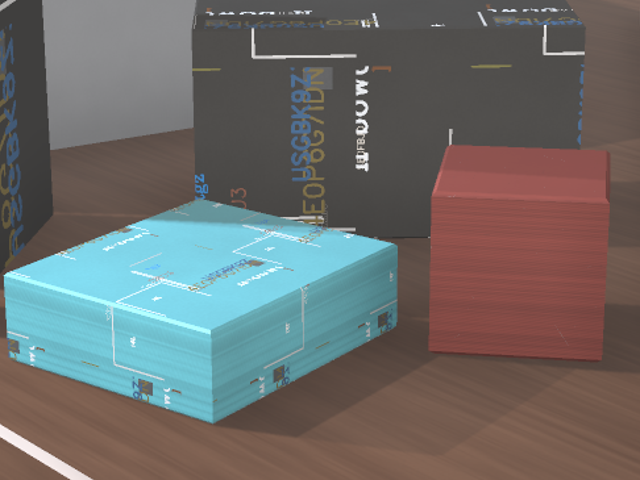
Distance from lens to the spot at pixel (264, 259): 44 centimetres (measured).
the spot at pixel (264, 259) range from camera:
44 centimetres
